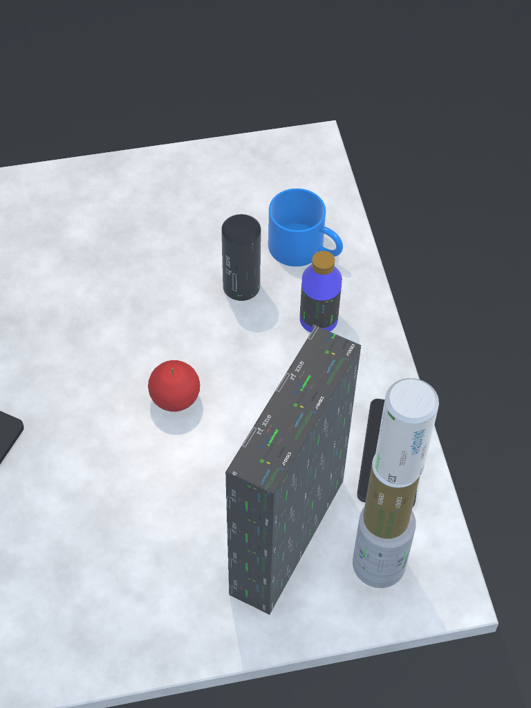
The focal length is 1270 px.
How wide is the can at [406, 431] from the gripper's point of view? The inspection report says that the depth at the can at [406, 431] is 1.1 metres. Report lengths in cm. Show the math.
Distance = 110.0 cm, as given
Endpoints: (380, 426), (431, 436)
Span in the image = √((431 − 380)² + (436 − 426)²) = 52 px
Actual span = distance × span in the image / focal length = 110.0 × 52 / 1270 = 4.5 cm
